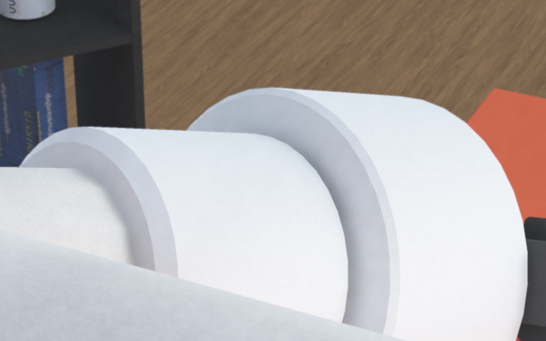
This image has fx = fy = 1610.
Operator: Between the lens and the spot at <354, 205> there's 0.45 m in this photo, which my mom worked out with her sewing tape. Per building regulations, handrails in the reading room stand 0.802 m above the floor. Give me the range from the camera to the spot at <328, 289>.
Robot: Approx. 0.44 m.
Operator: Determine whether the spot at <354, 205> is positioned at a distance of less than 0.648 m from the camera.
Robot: Yes.
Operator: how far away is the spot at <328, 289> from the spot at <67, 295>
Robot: Approx. 0.171 m.
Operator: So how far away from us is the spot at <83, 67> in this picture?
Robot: Approx. 2.174 m.
